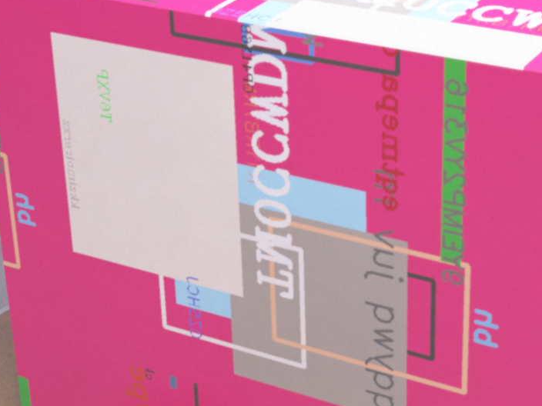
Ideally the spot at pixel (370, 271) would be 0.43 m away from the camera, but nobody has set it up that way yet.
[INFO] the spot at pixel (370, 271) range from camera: 0.448 m
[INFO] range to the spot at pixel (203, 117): 0.457 m
